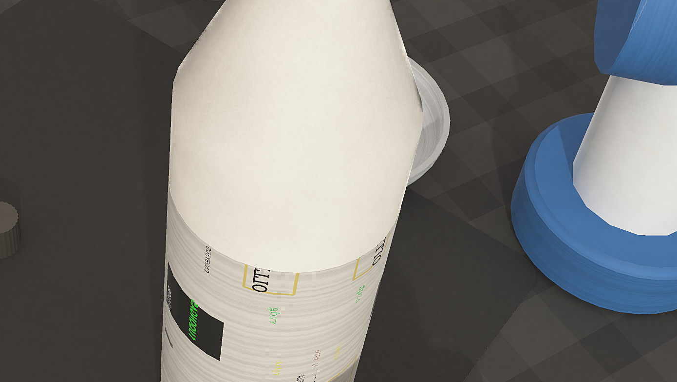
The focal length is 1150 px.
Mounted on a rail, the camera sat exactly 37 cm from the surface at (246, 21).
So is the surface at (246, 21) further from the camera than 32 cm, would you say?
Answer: Yes.
